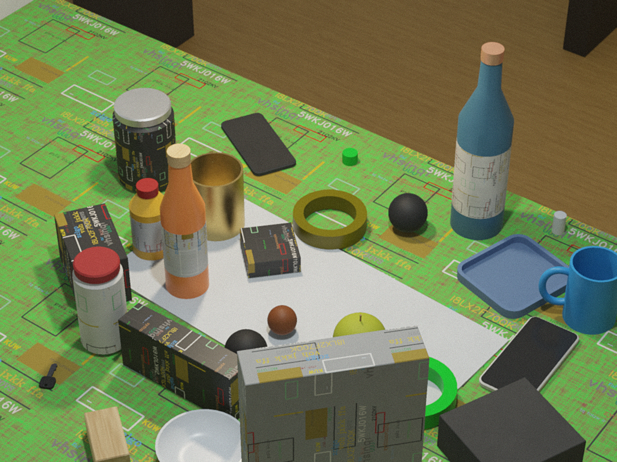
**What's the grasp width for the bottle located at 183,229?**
0.06m

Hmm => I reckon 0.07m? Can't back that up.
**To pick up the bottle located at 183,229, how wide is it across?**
0.06m

